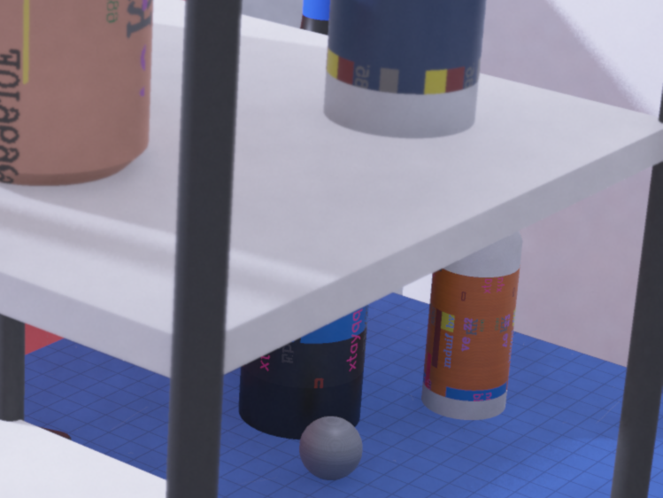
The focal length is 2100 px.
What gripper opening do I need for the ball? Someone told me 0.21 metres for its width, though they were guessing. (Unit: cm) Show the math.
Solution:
Distance from the camera ≈ 140.3 cm
Endpoints: (299, 448), (362, 448)
Size in pixels = 362 − 299 = 63 px
True size = distance from the camera × size in pixels / focal length = 140.3 × 63 / 2100 = 4.2 cm
